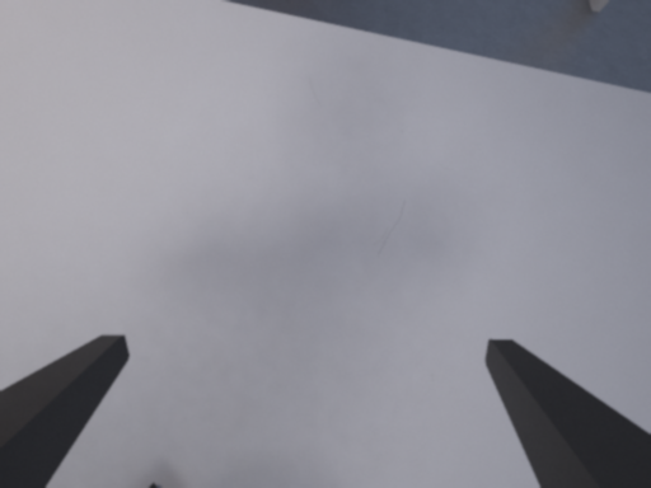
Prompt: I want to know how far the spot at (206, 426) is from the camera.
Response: The spot at (206, 426) sits about 19.2 cm away.

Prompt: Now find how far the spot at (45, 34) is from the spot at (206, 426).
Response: That's roughly 26.6 cm.

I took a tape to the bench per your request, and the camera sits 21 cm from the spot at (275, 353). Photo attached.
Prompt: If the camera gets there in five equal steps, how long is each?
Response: It works out to 4.2 cm.

